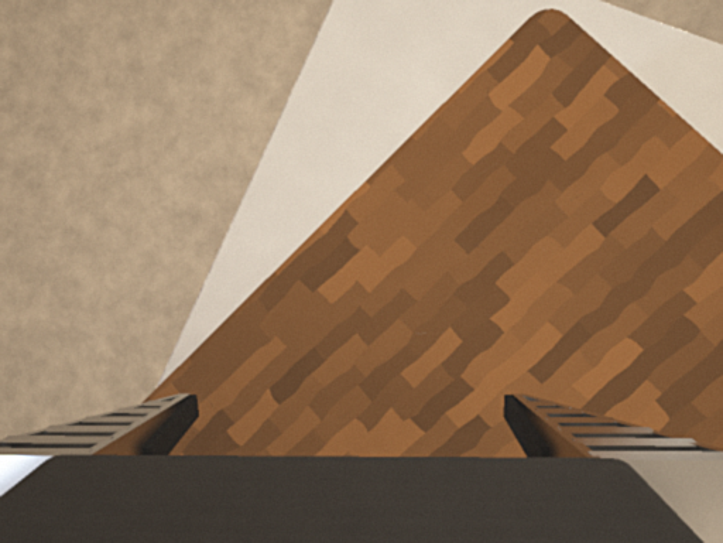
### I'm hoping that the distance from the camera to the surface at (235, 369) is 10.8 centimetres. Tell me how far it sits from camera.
The surface at (235, 369) sits about 21.8 centimetres away.

